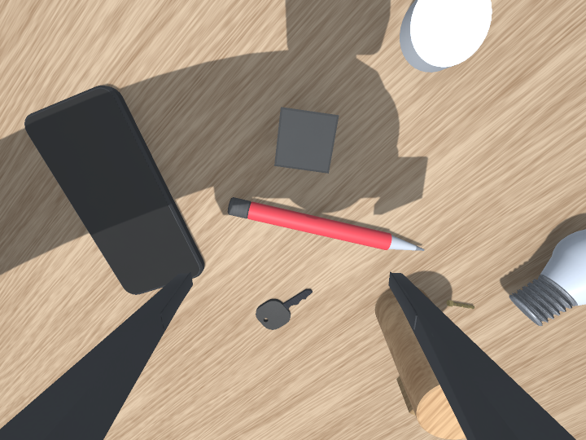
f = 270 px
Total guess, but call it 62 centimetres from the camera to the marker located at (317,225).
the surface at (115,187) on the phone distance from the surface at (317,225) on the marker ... 14.1 centimetres
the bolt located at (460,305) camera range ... 22.1 centimetres
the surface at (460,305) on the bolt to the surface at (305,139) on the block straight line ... 18.3 centimetres
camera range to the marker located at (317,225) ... 19.1 centimetres
